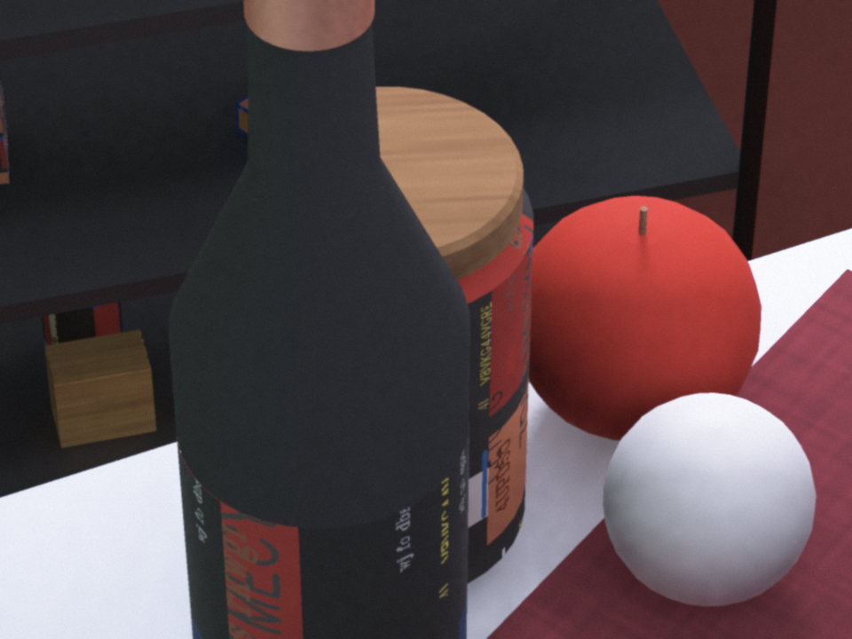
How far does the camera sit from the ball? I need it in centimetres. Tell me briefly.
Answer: 90.8 cm or so.
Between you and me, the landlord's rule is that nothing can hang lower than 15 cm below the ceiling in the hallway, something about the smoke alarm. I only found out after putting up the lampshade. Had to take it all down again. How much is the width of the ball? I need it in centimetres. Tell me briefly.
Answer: Around 6.4 cm, I'd say.
